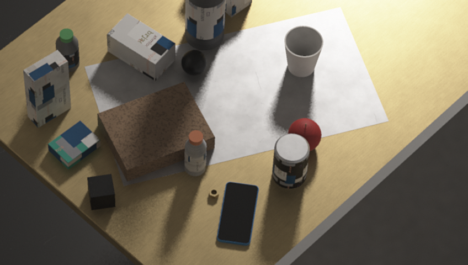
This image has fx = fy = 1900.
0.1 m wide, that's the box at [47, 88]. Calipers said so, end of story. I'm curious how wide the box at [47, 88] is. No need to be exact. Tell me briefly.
0.1 m
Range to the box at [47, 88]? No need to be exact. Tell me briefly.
The depth is 4.1 m.
